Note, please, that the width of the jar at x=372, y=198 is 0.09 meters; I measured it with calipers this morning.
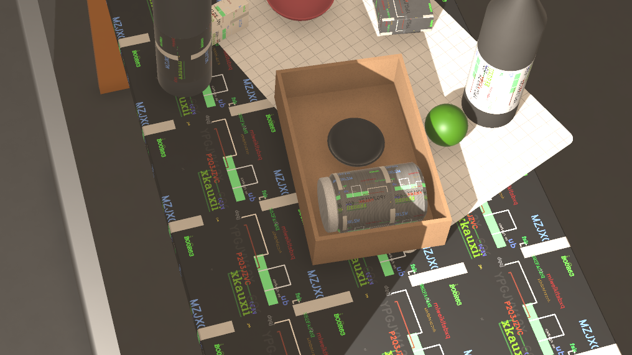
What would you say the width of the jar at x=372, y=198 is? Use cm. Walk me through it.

True span = 9.0 cm (as stated)
There's nothing to calculate: the width is 9.0 cm.
